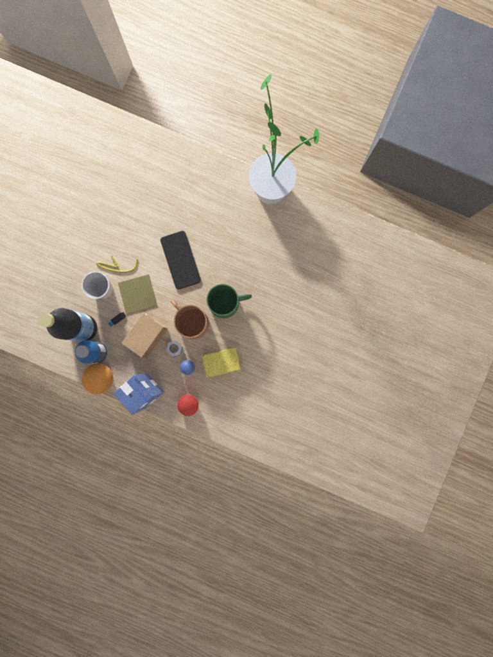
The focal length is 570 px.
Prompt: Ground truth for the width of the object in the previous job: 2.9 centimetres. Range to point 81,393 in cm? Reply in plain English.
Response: The depth at point 81,393 is 250 centimetres.

